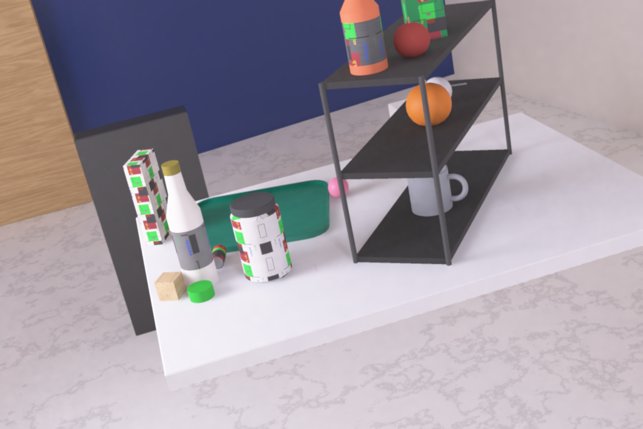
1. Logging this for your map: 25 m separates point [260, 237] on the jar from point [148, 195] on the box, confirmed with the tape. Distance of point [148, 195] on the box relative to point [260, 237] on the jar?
That 25 m doesn't fit this picture. I'd estimate 0.34 m.
